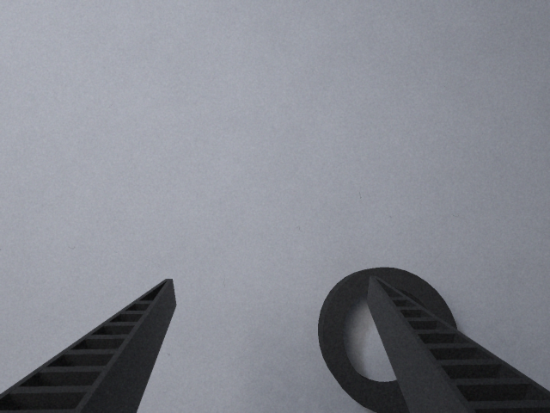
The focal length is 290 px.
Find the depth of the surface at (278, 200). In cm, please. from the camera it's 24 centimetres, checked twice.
24 centimetres

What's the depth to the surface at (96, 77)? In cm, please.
27 centimetres

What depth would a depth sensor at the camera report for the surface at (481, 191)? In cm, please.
25 centimetres

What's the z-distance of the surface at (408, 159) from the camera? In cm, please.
25 centimetres

